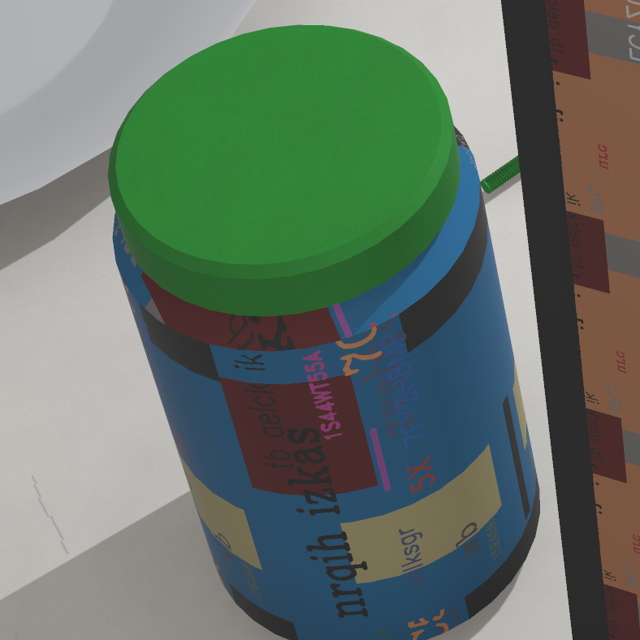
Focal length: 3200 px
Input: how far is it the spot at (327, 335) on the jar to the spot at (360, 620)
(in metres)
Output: roughly 0.093 m
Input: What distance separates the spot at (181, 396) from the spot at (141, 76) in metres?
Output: roughly 0.184 m
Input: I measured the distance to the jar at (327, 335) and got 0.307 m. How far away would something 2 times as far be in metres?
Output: 0.614 m
